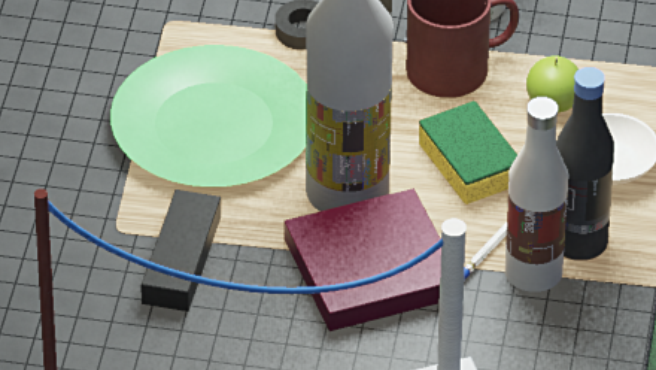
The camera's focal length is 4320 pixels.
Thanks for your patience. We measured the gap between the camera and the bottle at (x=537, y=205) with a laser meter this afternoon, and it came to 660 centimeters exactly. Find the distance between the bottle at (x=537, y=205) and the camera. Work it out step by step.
Depth = 660.0 cm (given)
So the depth is 660.0 cm.
